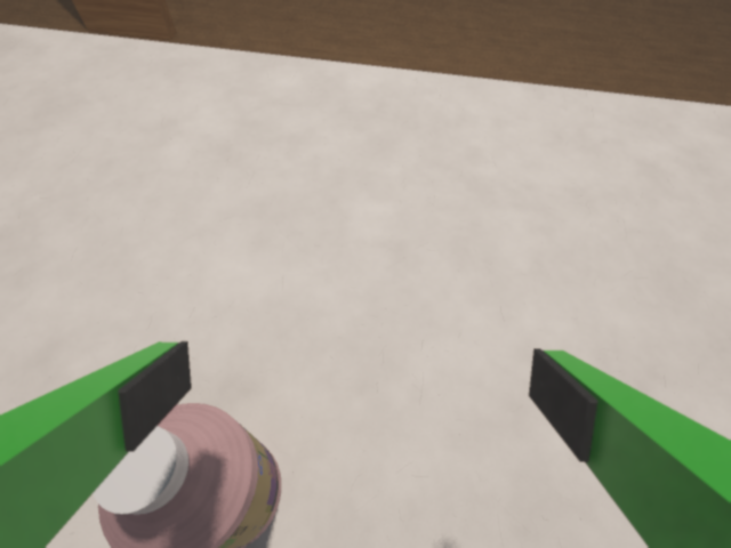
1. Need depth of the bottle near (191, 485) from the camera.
161 millimetres.
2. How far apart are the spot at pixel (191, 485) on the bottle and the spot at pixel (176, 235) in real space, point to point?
274 millimetres.
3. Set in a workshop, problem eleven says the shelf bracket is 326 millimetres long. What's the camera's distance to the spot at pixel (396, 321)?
337 millimetres.
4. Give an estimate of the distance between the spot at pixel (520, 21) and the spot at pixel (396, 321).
2120 millimetres.
